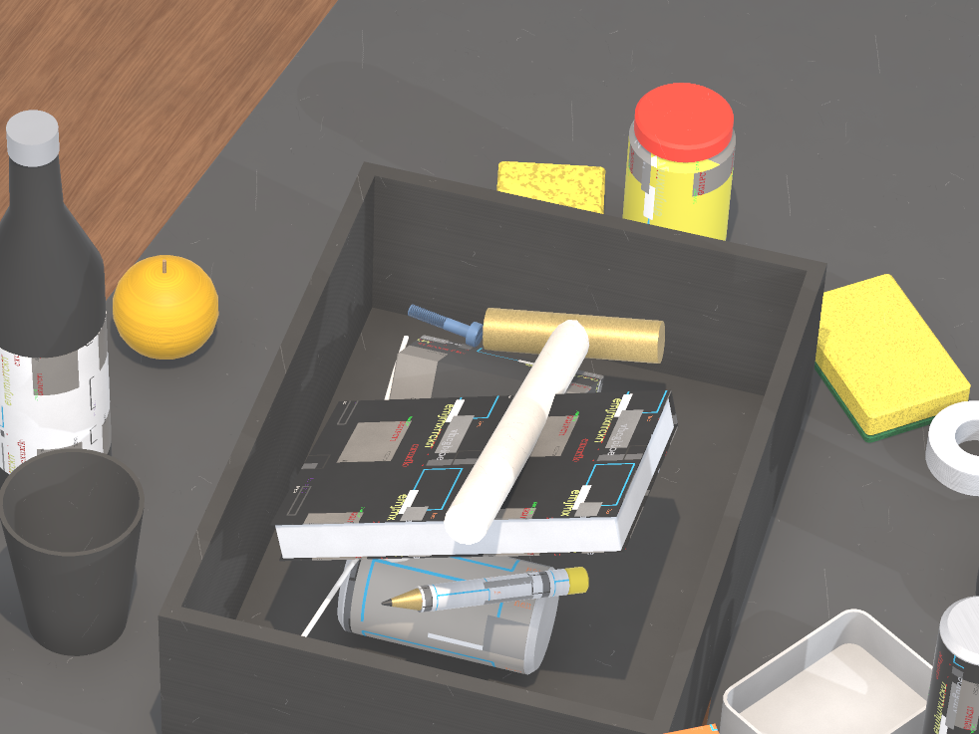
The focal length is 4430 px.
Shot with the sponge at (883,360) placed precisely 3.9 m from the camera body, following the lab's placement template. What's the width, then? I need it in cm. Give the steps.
Distance from the camera ≈ 390.0 cm (from the question)
Endpoints: (830, 392), (926, 325)
Span in pixels = sqrt((926 - 830)^2 + (392 - 325)^2) = 117 px
Physical span = distance from the camera * span in pixels / focal length = 390.0 * 117 / 4430 = 10.3 cm
